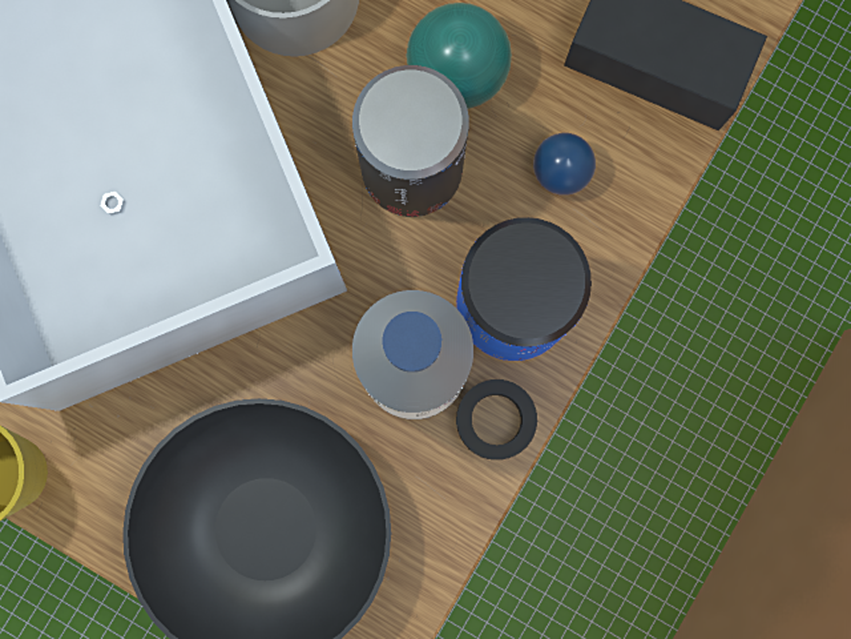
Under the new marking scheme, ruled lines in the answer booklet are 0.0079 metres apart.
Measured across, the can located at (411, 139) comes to 0.06 metres.
